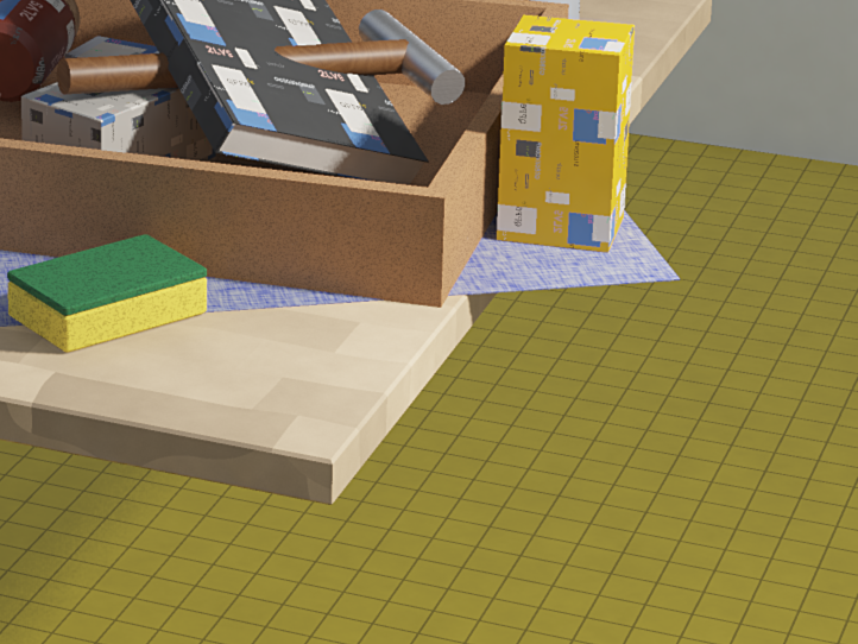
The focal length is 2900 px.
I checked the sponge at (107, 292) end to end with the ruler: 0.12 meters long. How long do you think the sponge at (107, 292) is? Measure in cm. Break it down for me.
Physical size = 12.0 cm, as given
Answer: 12.0 cm
